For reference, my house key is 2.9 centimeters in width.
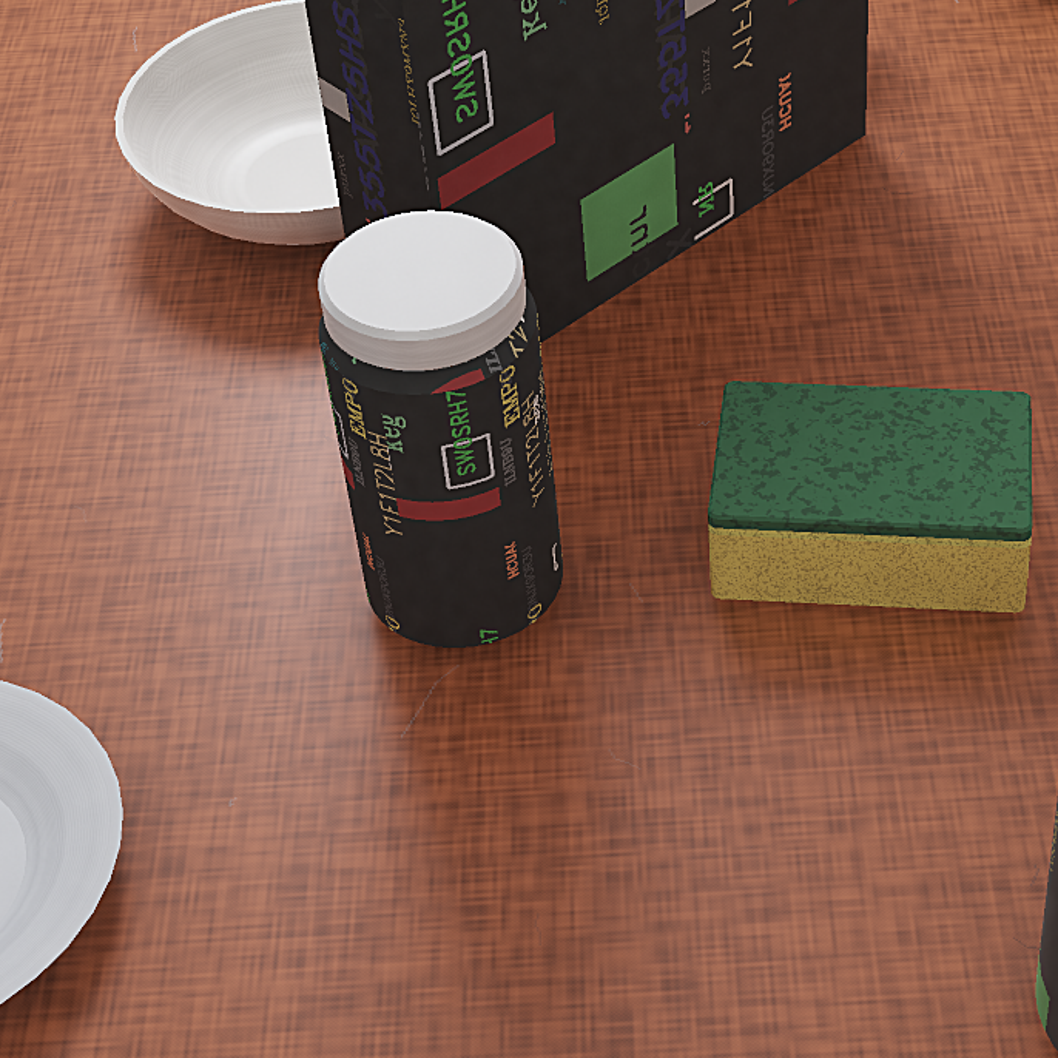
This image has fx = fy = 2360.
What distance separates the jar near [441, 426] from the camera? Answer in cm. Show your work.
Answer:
Actual span ≈ 6.4 cm
Edge pixels: (339, 448), (547, 409)
Span in the image = √((547 - 339)² + (448 - 409)²) = 212 px
Depth = focal length × actual span / span in the image = 2360 × 6.4 / 212 = 71.2 cm
